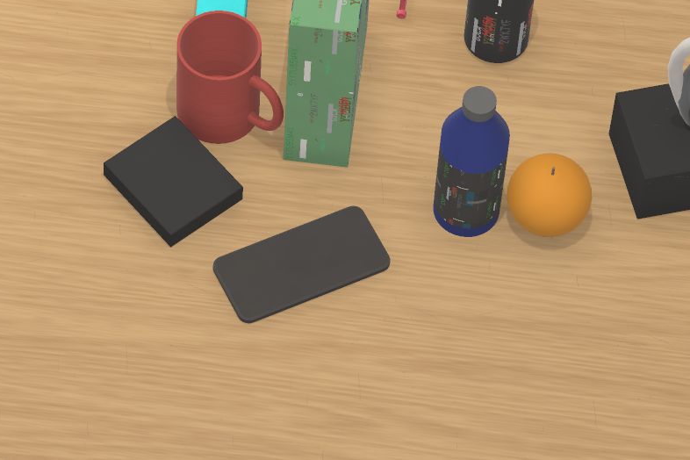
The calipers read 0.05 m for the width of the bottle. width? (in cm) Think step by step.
Real size = 5.0 cm (given)
Answer: 5.0 cm
